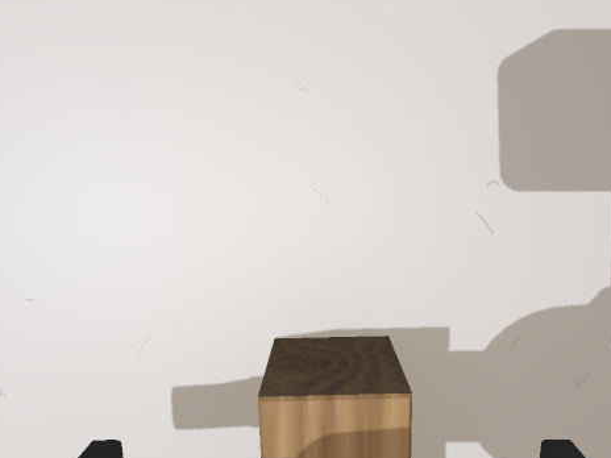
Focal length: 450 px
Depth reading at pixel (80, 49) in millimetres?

123 mm

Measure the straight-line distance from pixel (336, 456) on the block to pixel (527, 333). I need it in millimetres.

70 mm

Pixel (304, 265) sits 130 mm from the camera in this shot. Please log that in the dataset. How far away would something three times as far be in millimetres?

390 mm

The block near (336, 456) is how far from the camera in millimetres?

97 mm

